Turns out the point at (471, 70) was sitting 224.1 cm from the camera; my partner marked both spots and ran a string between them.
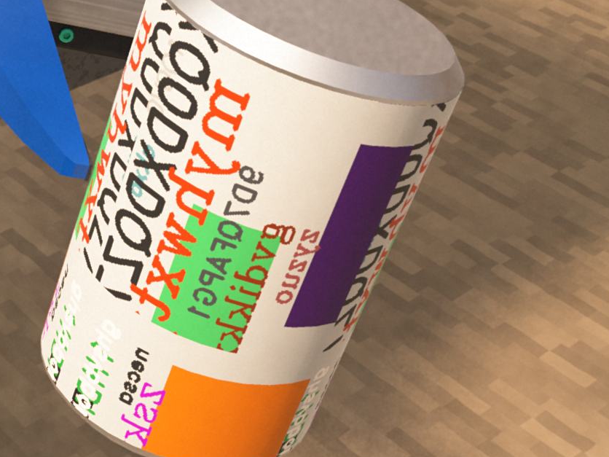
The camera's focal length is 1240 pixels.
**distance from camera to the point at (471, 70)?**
224.1 cm from the camera.

